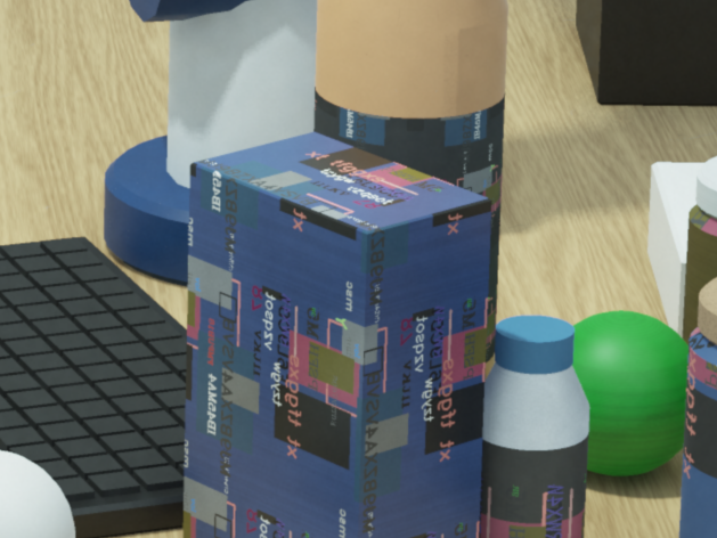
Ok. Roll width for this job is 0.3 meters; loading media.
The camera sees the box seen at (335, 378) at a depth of 2.12 meters.
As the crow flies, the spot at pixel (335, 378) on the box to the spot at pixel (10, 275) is 0.37 meters.
